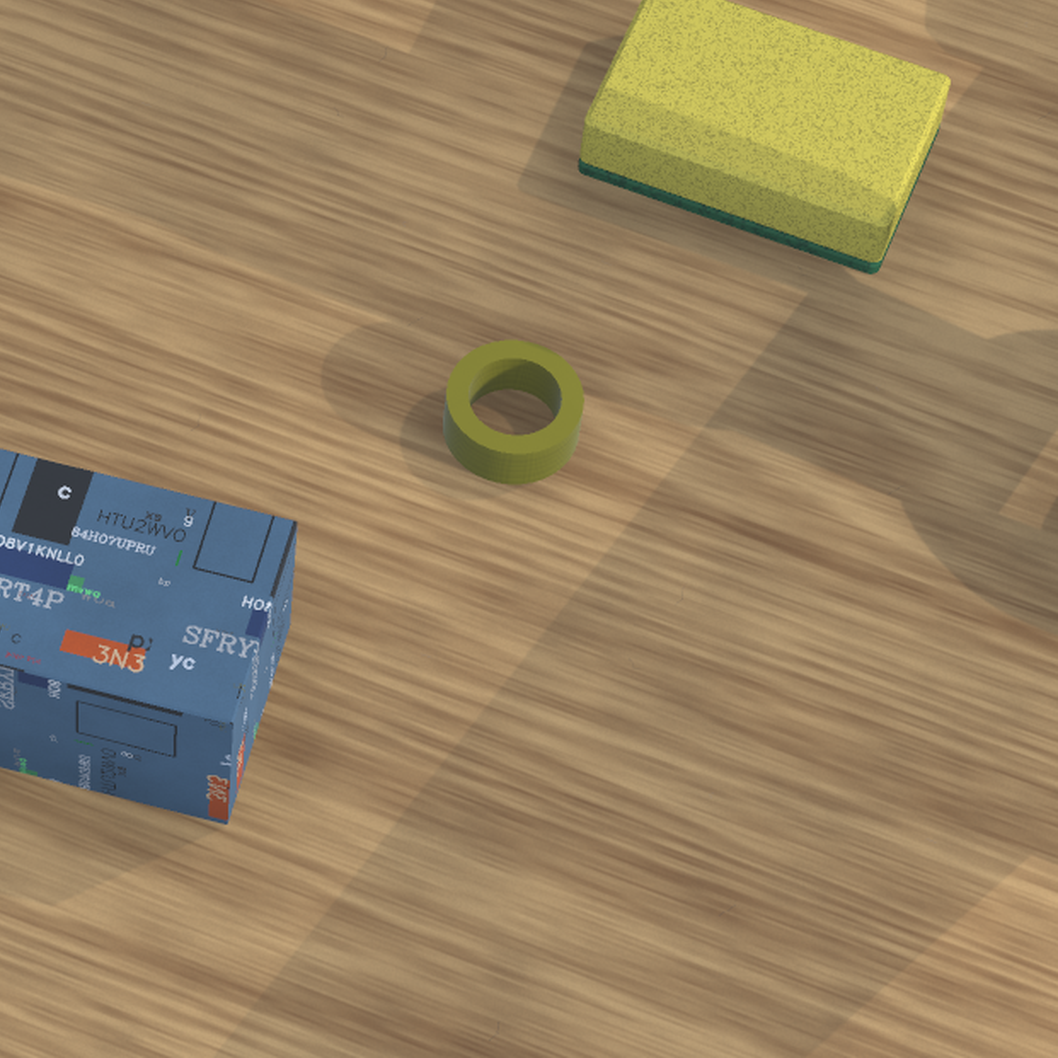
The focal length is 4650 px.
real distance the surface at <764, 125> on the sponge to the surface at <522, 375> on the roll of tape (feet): 0.4
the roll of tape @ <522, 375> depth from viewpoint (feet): 5.3
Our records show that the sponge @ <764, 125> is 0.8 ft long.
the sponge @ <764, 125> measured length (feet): 0.8
